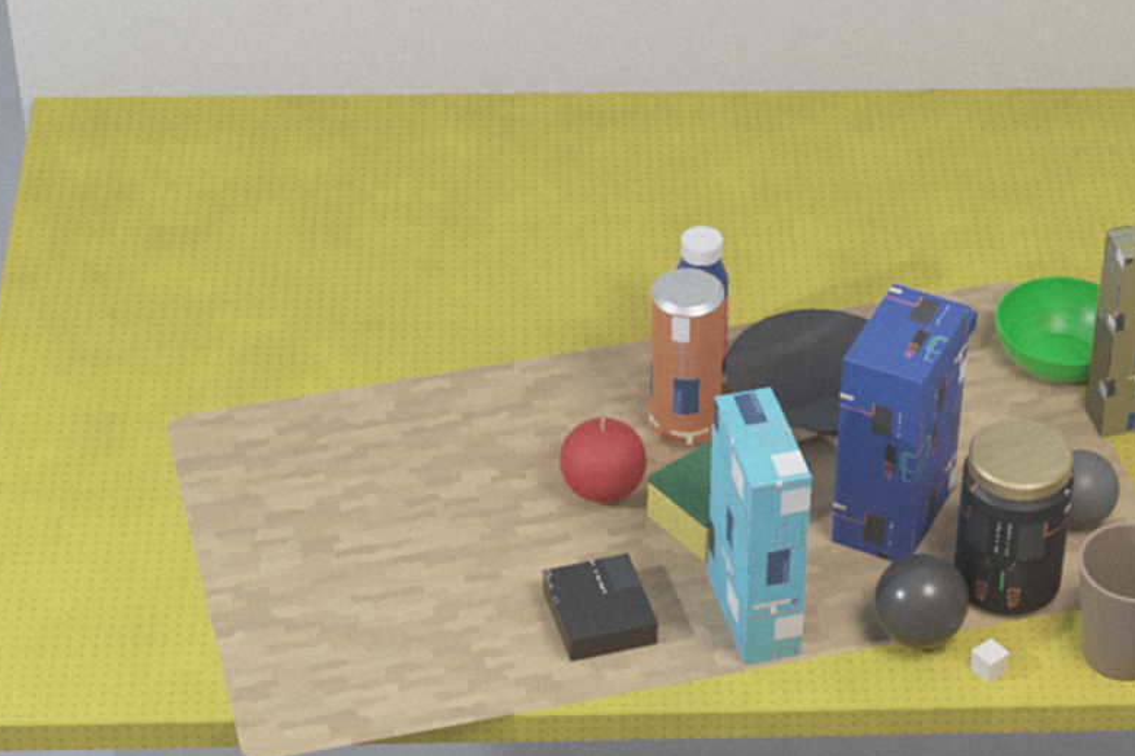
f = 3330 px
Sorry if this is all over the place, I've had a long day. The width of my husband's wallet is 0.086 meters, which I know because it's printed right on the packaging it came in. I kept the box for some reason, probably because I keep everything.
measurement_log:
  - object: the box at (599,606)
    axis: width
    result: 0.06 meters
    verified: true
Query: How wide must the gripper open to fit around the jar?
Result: 0.07 meters
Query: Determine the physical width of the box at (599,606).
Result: 0.06 meters
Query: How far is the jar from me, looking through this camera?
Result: The depth is 2.03 meters.
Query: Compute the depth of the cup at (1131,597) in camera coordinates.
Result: 2.07 meters from the camera.
